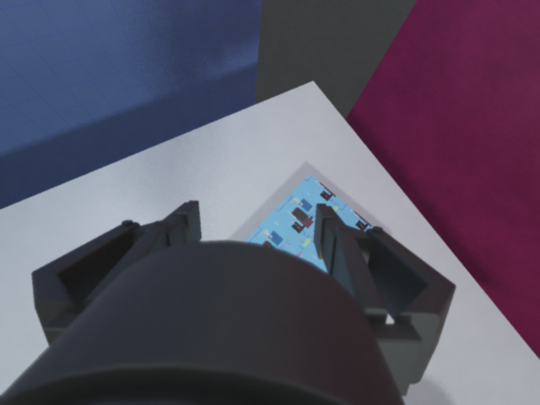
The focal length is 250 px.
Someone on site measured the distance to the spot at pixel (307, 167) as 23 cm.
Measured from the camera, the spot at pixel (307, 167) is 23 cm away.
